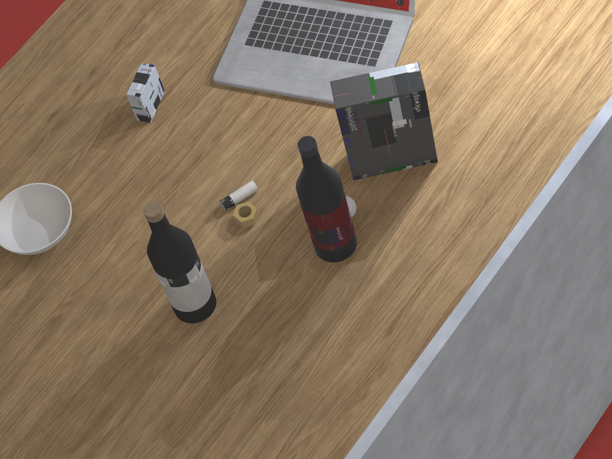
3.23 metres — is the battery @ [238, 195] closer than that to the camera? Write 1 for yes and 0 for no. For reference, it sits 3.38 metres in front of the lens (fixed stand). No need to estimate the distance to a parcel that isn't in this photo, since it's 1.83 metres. 0
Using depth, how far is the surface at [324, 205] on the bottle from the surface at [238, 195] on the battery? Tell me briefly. It comes to 0.33 metres.
